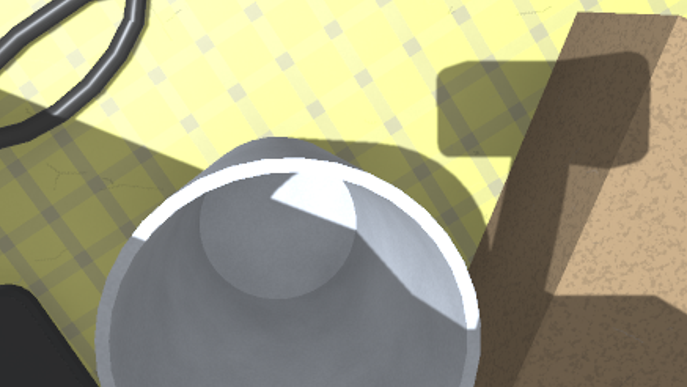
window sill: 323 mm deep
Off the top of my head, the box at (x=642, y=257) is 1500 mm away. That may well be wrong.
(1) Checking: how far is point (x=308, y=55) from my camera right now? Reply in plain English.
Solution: 270 mm or so.
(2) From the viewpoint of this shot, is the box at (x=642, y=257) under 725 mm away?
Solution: Yes
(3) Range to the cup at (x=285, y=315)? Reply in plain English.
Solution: It's 272 mm away.
